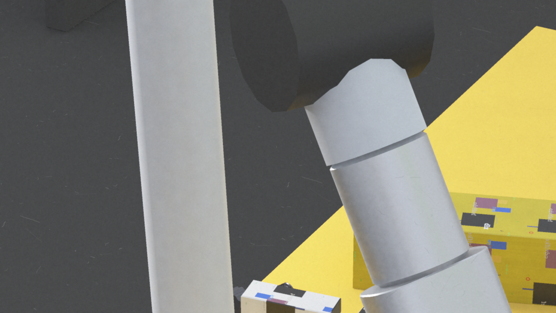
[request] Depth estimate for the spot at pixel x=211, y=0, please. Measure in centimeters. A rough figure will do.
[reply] 139
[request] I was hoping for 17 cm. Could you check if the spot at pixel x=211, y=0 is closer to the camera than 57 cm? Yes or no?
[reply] No.
